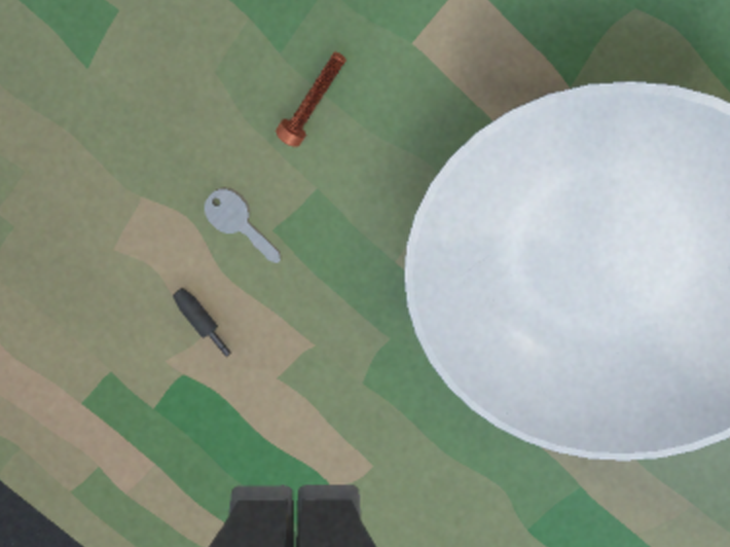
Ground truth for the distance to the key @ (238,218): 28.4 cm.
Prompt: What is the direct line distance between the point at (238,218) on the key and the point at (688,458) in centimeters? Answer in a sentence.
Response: The Euclidean distance from the point at (238,218) on the key to the point at (688,458) measures 17.1 cm.

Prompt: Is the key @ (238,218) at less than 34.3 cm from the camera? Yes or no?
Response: yes

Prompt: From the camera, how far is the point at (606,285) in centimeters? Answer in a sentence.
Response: Measured from the camera, the point at (606,285) is 26.1 cm away.

